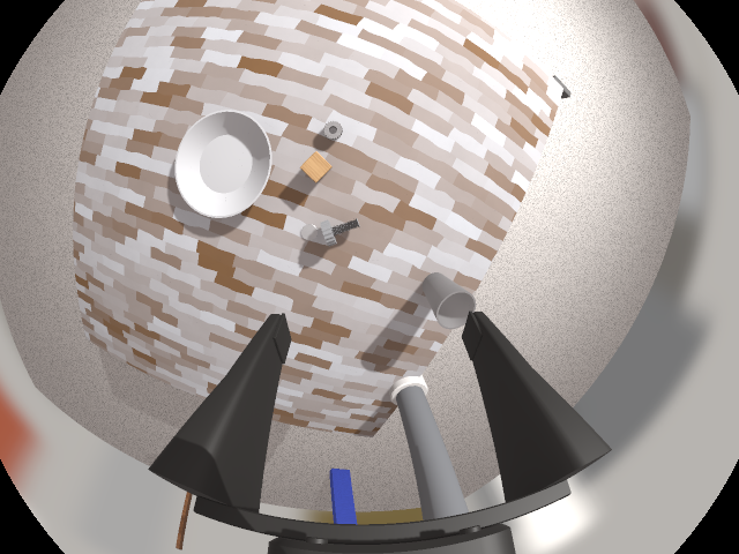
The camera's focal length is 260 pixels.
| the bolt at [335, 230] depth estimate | 37 centimeters |
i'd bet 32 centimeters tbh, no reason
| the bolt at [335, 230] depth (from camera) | 37 centimeters |
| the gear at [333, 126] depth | 32 centimeters |
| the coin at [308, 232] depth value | 39 centimeters |
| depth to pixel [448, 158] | 37 centimeters |
